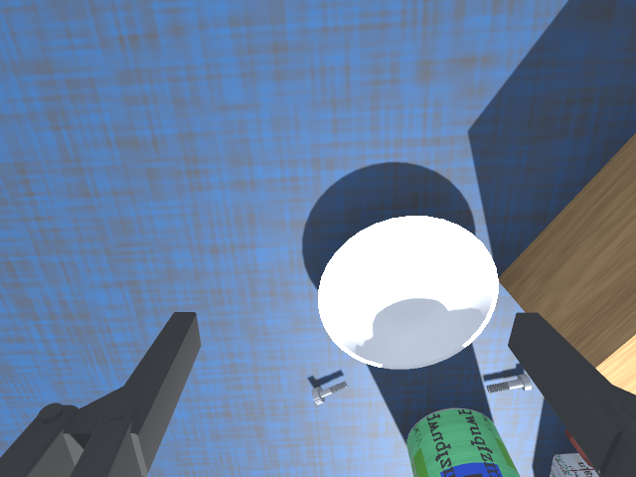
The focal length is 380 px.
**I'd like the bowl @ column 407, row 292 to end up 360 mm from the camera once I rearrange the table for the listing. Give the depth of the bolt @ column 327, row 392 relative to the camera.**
Close to 287 mm.

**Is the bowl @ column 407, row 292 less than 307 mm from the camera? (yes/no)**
Yes

